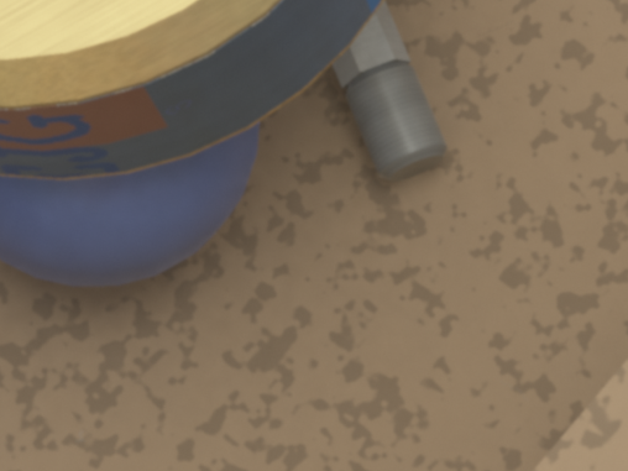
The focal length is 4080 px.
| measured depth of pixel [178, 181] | 47.8 cm |
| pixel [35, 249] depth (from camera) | 48.2 cm |
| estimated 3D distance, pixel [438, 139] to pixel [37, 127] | 7.5 cm |
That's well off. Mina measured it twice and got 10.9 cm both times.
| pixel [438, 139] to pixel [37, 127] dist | 10.9 cm |
